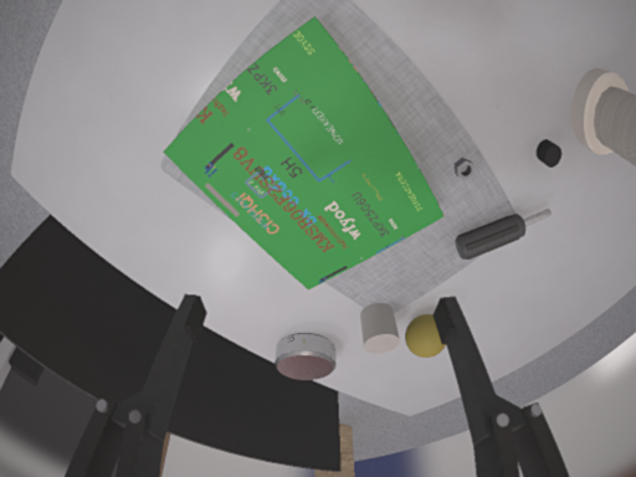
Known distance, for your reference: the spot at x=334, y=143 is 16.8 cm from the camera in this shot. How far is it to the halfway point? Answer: 8.4 cm
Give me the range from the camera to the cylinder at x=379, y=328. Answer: Roughly 26.2 cm
